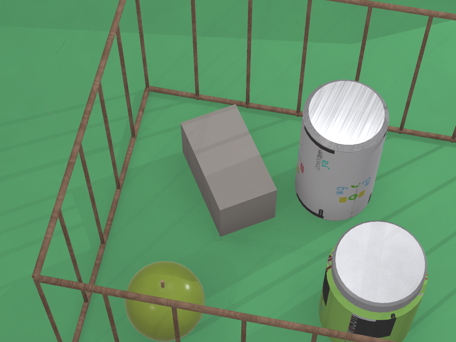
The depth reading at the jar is 76.2 cm.
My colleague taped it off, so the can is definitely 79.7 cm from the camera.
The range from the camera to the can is 79.7 cm.
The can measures 6.4 cm across.
